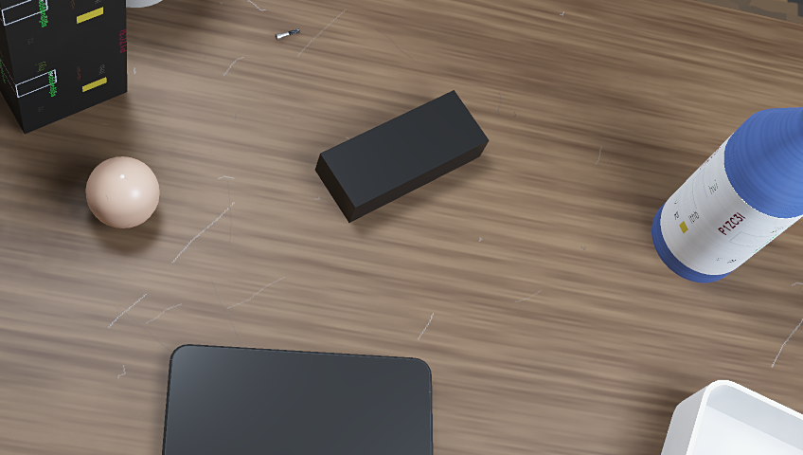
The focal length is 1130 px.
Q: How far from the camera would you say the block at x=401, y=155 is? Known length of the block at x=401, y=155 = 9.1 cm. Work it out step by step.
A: True span ≈ 9.1 cm (your figure)
Endpoints: (328, 190), (472, 118)
Apparent span = √((472 - 328)² + (190 - 118)²) = 161 px
Depth = focal length · true span / apparent span = 1130 · 9.1 / 161 = 63.9 cm
